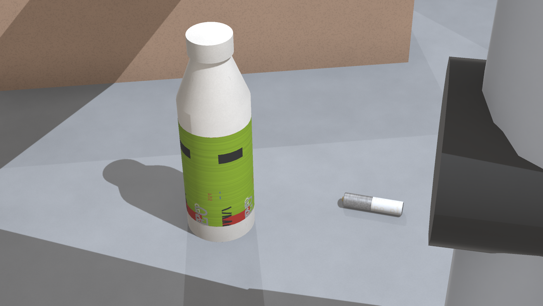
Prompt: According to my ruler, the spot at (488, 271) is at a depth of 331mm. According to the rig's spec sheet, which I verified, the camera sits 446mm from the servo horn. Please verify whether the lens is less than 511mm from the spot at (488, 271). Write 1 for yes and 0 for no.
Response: 1

